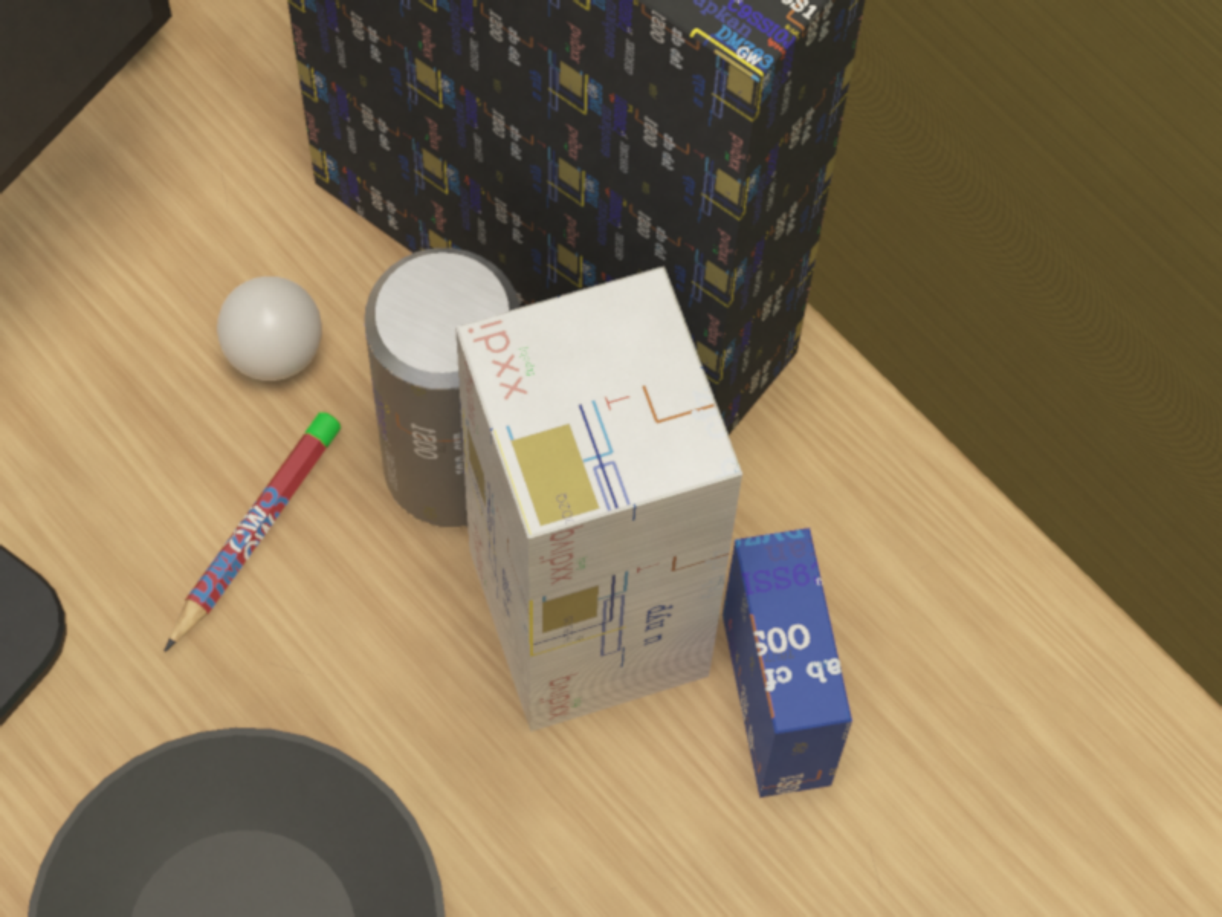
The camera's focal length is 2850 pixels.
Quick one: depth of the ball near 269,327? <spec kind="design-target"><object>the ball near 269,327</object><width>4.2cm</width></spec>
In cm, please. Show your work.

Real size: about 3.9 cm
Endpoints: (217, 328), (321, 328)
Size in pixels = 321 - 217 = 104 px
Distance from the camera = focal length * real size / size in pixels = 2850 * 3.9 / 104 = 106.9 cm
